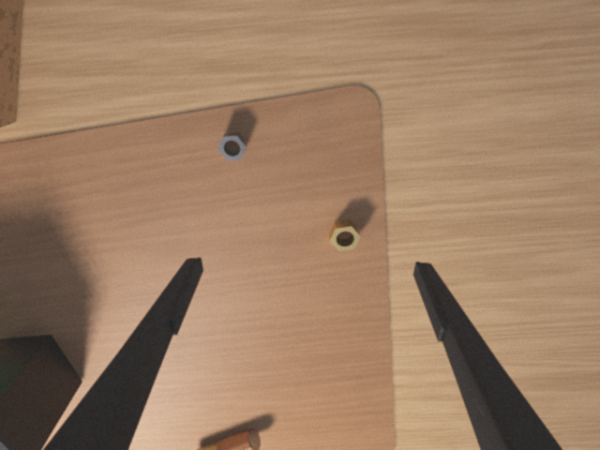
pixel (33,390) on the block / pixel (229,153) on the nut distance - 21.5 cm
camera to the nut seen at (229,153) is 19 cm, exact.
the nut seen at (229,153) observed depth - 19 cm
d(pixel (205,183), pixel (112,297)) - 11.6 cm
